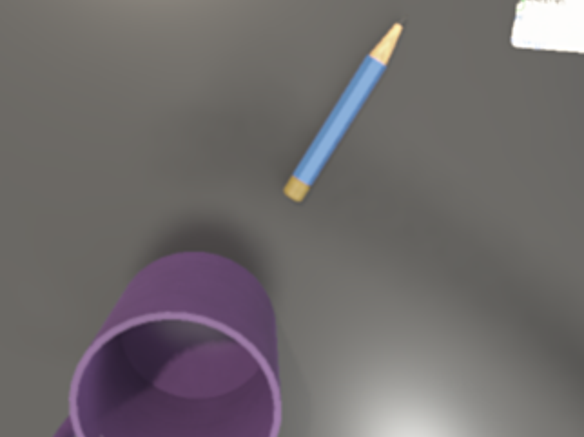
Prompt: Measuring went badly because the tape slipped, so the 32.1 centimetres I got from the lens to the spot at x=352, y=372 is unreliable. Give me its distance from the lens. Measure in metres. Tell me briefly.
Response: In camera coordinates, the spot at x=352, y=372 has a depth of 0.336 metres.

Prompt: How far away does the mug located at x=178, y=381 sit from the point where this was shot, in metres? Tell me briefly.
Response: Relative to the camera, the mug located at x=178, y=381 sits at a depth of 0.327 metres.

